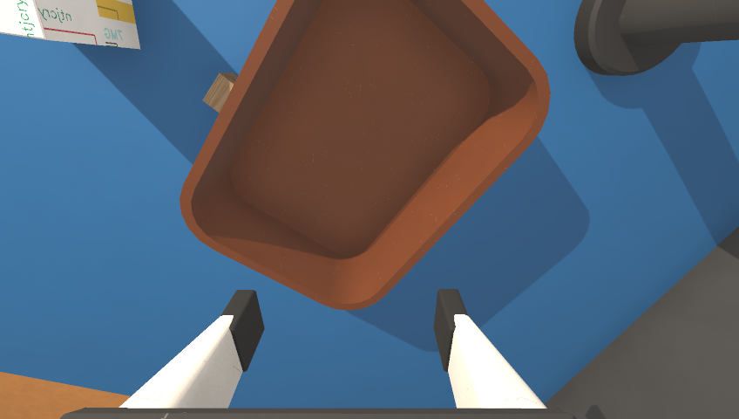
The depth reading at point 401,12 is 23 centimetres.
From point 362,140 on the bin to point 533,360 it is 42 centimetres.
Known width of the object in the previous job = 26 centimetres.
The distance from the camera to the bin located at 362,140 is 28 centimetres.
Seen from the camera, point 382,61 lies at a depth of 25 centimetres.
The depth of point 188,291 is 35 centimetres.
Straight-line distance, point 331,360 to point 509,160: 36 centimetres.
